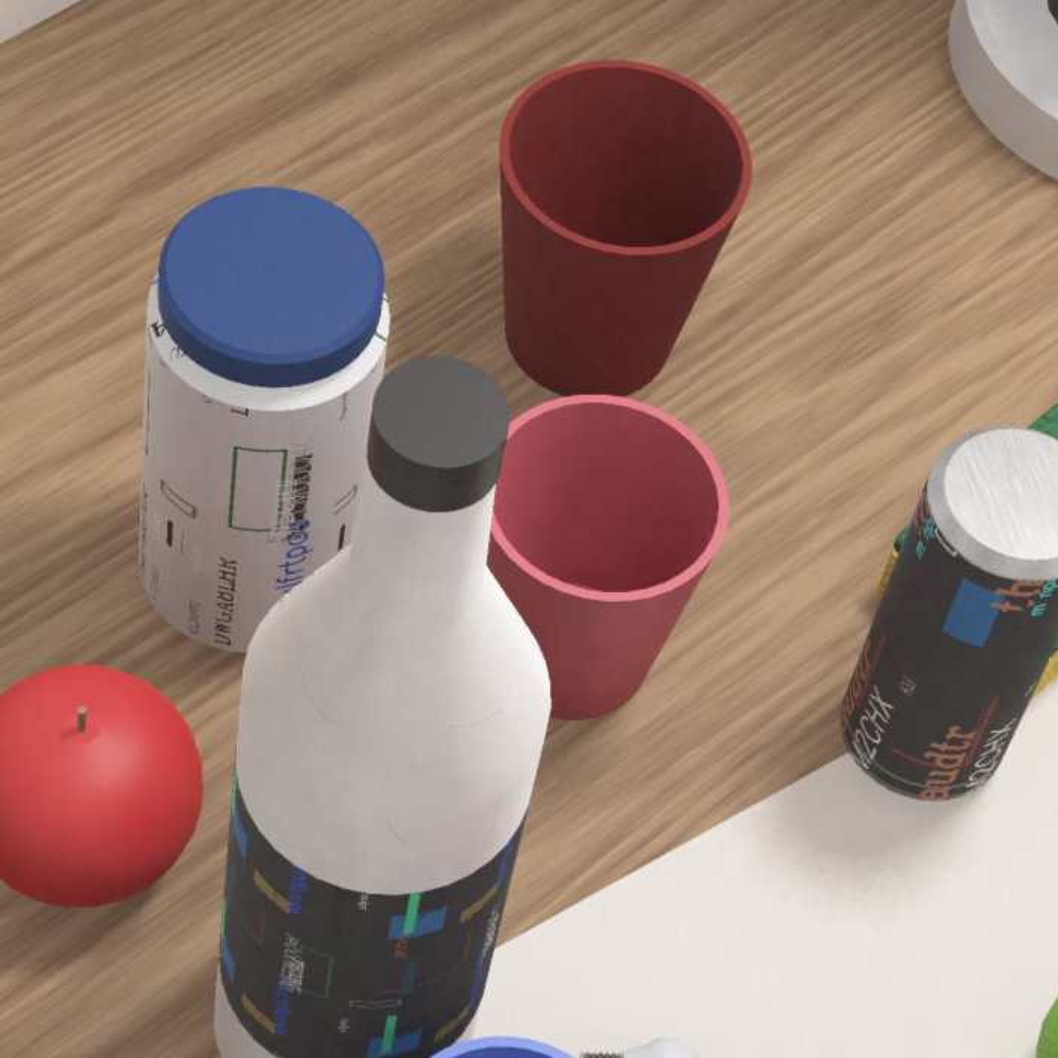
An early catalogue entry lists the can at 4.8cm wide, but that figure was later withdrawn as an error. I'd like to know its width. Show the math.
Depth ≈ 93.8 cm
Edge pixels: (888, 580), (1054, 647)
Apparent size = √((1054 - 888)² + (647 - 580)²) = 179 px
Focal length ≈ 3220 px
True size = depth × apparent size / focal length = 93.8 × 179 / 3220 = 5.2 cm
